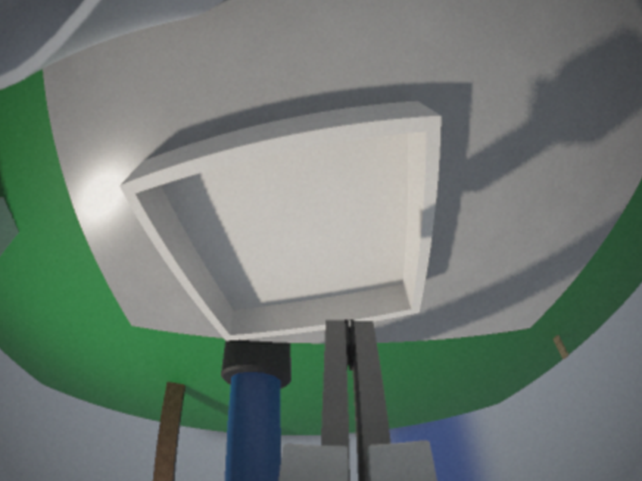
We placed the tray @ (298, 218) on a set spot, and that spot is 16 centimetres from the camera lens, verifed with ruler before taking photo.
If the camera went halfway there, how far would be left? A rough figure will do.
8 centimetres

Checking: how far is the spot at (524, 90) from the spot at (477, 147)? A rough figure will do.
about 5 centimetres

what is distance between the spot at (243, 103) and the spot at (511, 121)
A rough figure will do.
about 15 centimetres

